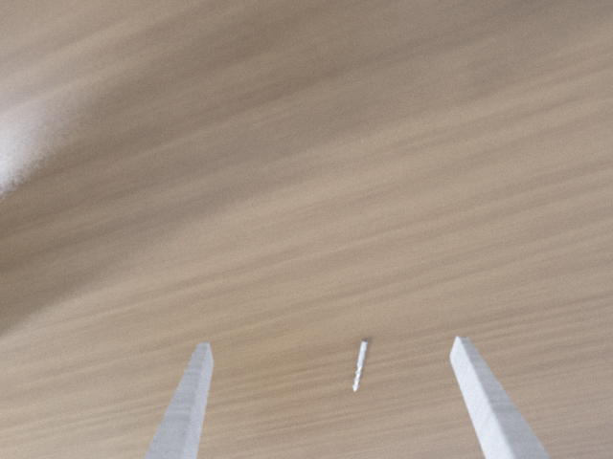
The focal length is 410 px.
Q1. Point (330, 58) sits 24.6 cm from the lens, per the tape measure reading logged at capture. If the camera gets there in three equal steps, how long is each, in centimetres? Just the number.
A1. 8.2

